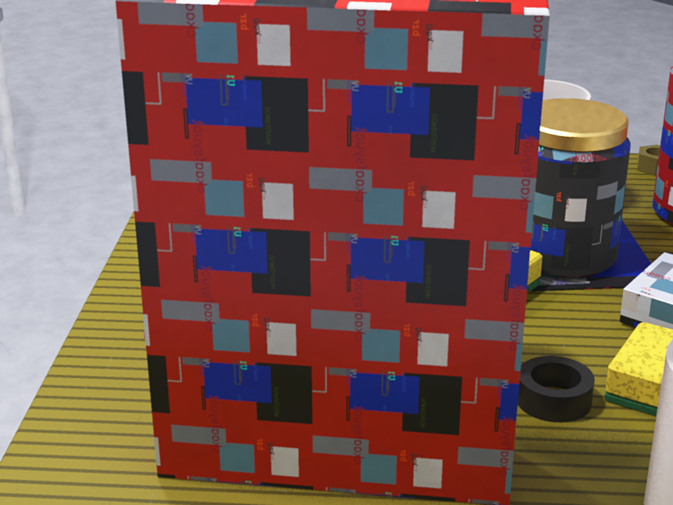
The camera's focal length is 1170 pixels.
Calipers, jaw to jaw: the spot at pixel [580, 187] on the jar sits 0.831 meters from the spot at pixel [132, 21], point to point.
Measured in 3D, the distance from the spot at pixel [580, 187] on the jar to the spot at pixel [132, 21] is 0.831 meters.
